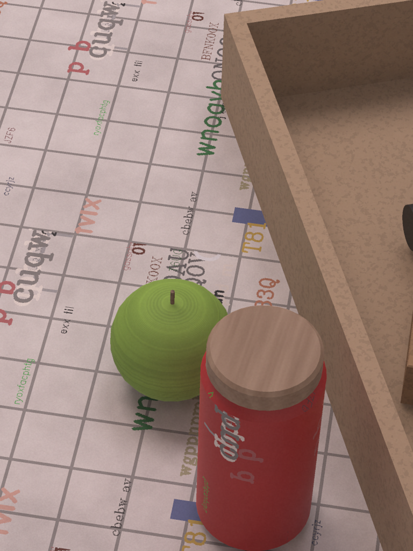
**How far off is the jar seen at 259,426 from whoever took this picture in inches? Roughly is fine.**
About 34 inches

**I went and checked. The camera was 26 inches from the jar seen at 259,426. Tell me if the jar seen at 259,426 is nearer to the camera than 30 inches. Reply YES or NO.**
YES

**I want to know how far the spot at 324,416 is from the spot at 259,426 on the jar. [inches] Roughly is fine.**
About 5 inches

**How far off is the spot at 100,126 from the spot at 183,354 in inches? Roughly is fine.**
About 8 inches

